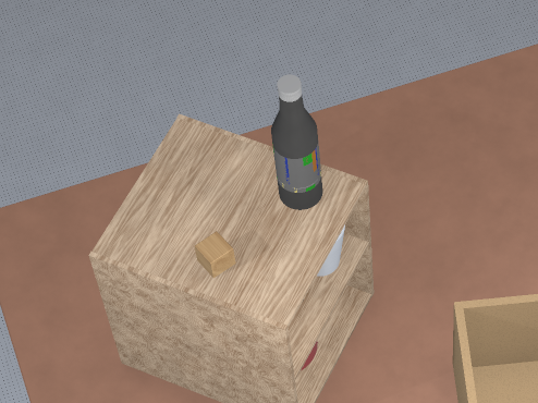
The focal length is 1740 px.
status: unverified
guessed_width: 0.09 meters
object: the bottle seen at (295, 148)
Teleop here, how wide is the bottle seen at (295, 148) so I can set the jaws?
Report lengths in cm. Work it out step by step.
Depth ≈ 225.2 cm
Opposite edges: (272, 144), (316, 140)
Apparent span = √((316 − 272)² + (144 − 140)²) = 44 px
Real span = depth × apparent span ÷ focal length = 225.2 × 44 ÷ 1740 = 5.7 cm
